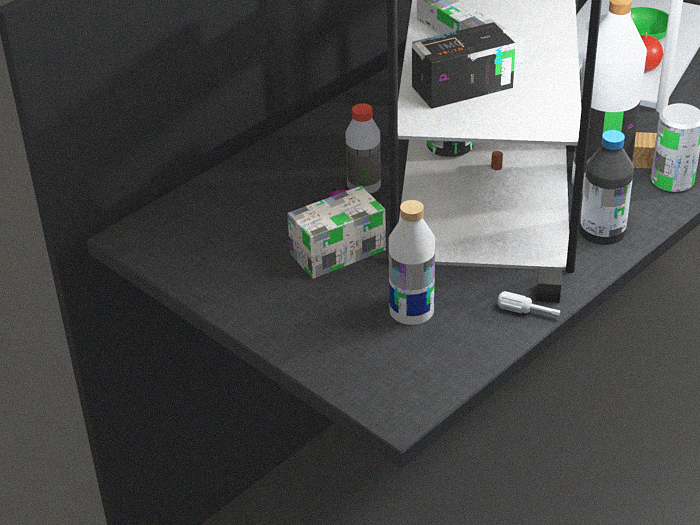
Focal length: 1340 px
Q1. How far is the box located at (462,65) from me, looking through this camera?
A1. 5.9 ft

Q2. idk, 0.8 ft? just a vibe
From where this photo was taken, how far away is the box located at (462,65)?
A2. 5.9 ft

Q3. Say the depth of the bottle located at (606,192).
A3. 6.2 ft

